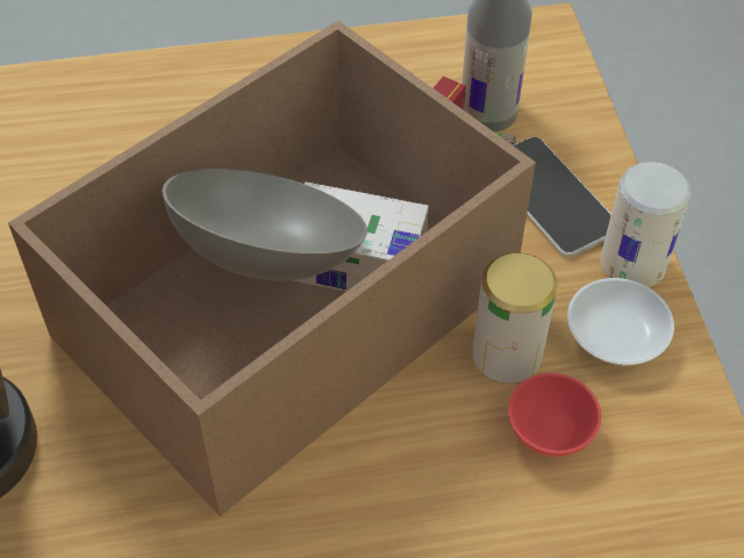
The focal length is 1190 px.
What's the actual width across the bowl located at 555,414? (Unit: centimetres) around 8.1cm
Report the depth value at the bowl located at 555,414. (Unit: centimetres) around 109cm
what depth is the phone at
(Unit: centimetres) around 123.9cm
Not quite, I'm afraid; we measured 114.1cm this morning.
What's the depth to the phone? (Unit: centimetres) 114.1cm
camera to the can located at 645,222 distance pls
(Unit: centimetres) around 101.1cm
